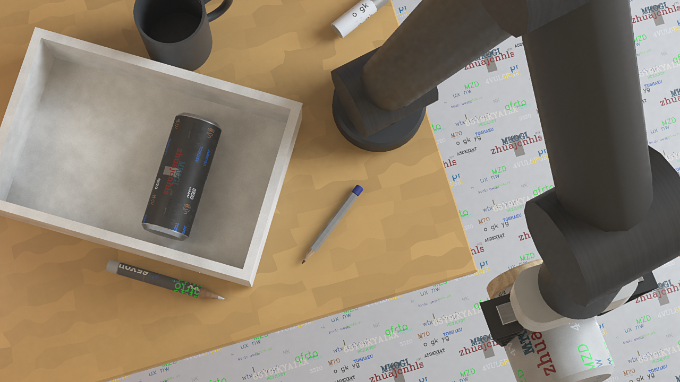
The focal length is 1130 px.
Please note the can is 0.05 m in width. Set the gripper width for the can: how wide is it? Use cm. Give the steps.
Real size = 5.0 cm (as stated)
There's nothing to calculate: the width is 5.0 cm.
